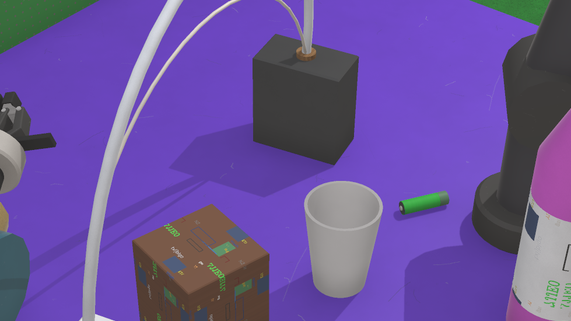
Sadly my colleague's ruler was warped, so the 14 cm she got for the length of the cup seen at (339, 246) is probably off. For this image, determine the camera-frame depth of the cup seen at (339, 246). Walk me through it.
Physical size ≈ 10.5 cm
Edges: (340, 181), (353, 294)
Size in the image = √((353 − 340)² + (294 − 181)²) = 114 px
Focal length ≈ 1150 px
Distance from the camera = focal length × physical size / size in the image = 1150 × 10.5 / 114 = 105.9 cm
